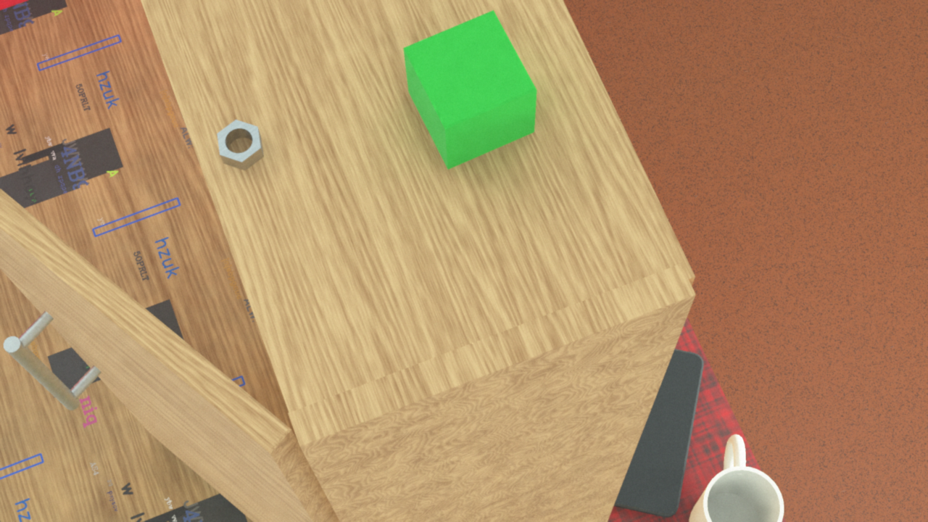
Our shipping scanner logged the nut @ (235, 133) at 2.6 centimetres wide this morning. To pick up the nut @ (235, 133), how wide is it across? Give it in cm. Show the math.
True size = 2.6 cm (from the question)
There's nothing to calculate: the width is 2.6 cm.
